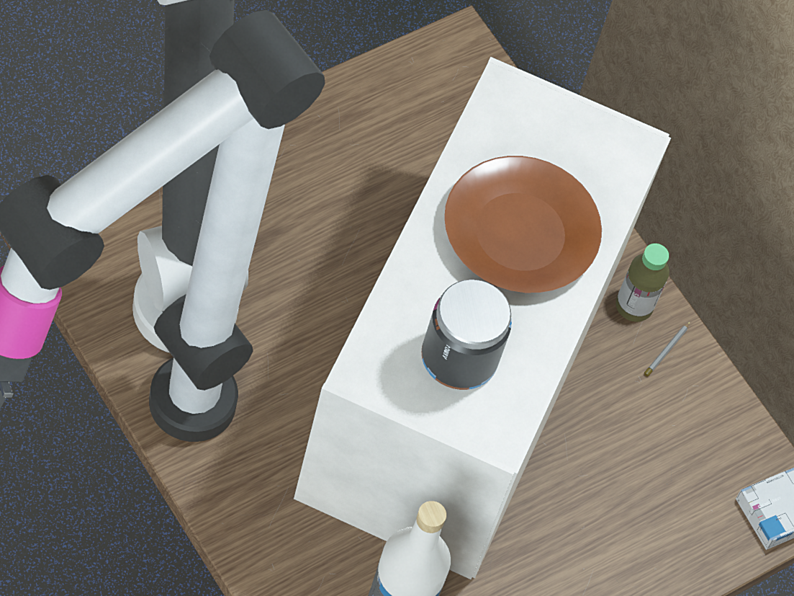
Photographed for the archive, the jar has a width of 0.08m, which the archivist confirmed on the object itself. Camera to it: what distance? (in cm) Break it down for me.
Real span ≈ 8.0 cm, as given
Opposite edges: (429, 321), (504, 347)
Span in the image = √((504 − 429)² + (347 − 321)²) = 79 px
Focal length ≈ 2840 px
Distance = focal length × real span / span in the image = 2840 × 8.0 / 79 = 287.6 cm
